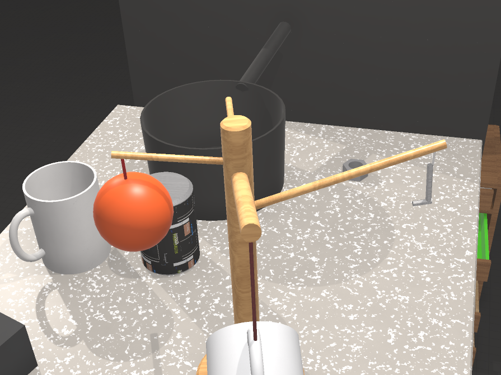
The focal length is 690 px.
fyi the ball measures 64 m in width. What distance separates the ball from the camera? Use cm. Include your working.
64 m can't be right, so I'll go by the picture.
Physical size ≈ 6.4 cm
Edge pixels: (105, 239), (161, 183)
Size in the image = √((161 − 105)² + (239 − 183)²) = 79 px
Distance = focal length × physical size / size in the image = 690 × 6.4 / 79 = 55.9 cm
